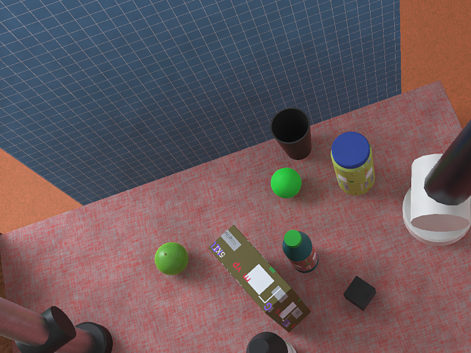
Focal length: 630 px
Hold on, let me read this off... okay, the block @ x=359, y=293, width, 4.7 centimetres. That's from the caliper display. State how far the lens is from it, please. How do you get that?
True size = 4.7 cm (your figure)
Edge pixels: (349, 285), (370, 300)
Apparent size = √((370 - 349)² + (300 - 285)²) = 26 px
Distance = focal length · true size / apparent size = 630 · 4.7 / 26 = 113.9 cm
